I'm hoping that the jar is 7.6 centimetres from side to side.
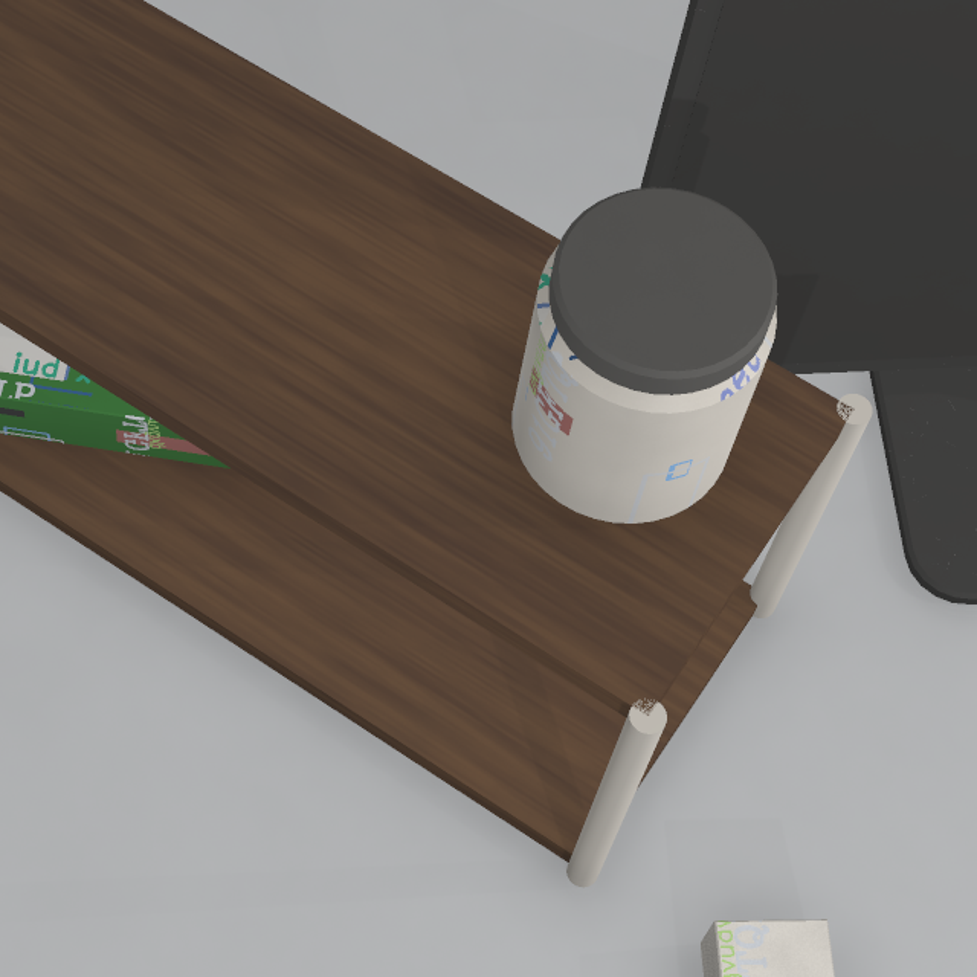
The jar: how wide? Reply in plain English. The physical width of the jar comes out to 8.1 centimetres.
